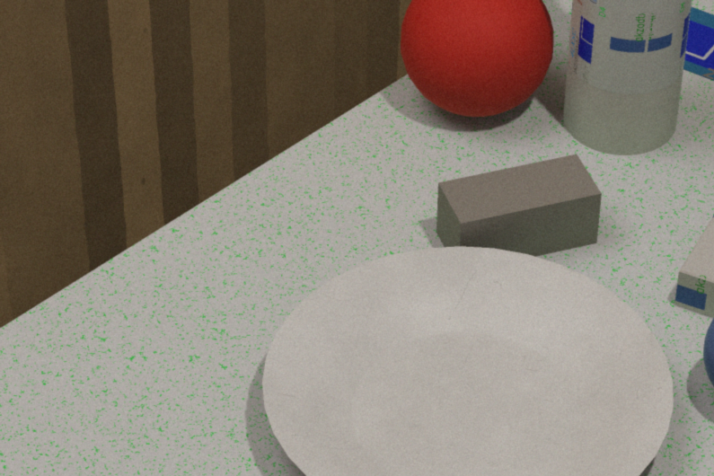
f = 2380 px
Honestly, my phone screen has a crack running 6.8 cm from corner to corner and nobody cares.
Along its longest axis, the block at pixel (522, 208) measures 8 cm.
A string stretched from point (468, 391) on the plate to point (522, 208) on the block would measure 11 cm.
